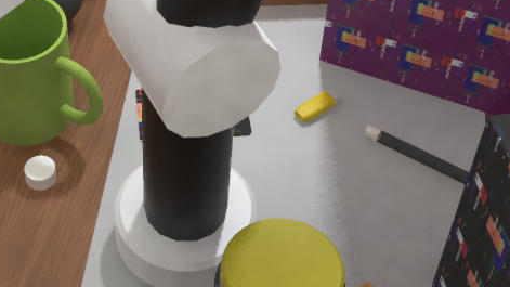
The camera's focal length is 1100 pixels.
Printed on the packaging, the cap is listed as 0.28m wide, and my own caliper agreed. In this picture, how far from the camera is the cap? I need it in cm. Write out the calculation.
0.28m can't be right, so I'll go by the picture.
Actual size ~ 2.2 cm
Edge pixels: (25, 173), (55, 173)
Apparent size = 55 - 25 = 30 px
Depth = focal length * actual size / apparent size = 1100 * 2.2 / 30 = 80.7 cm
